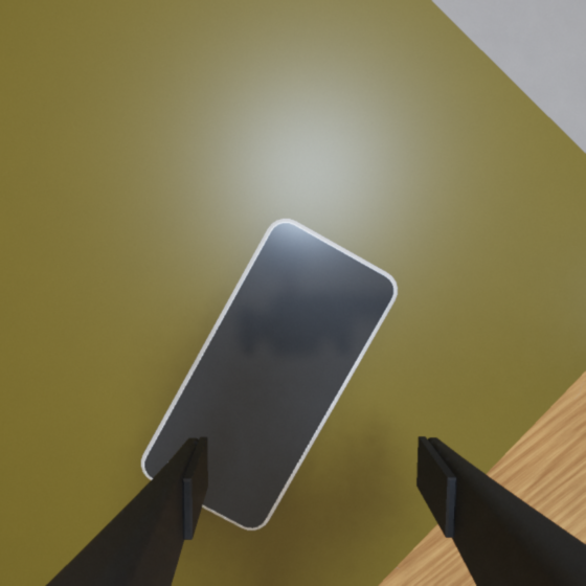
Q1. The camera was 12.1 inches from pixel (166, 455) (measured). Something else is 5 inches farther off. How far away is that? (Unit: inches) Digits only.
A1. 17.1

